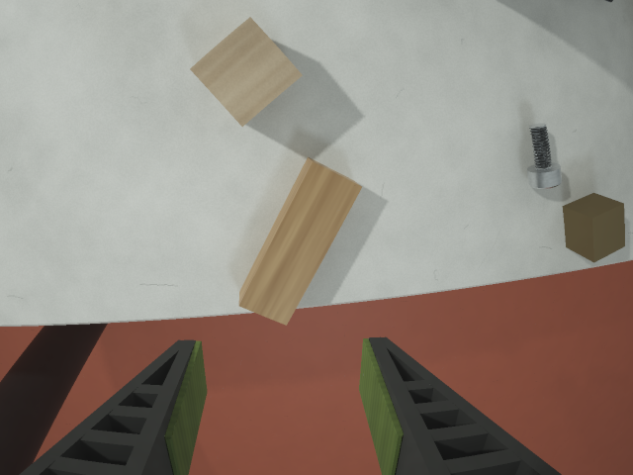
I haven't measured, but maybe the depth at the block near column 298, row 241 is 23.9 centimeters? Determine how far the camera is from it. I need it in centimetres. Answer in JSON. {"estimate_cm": 19.4}
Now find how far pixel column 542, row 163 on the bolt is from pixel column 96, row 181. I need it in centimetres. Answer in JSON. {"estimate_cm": 22.3}
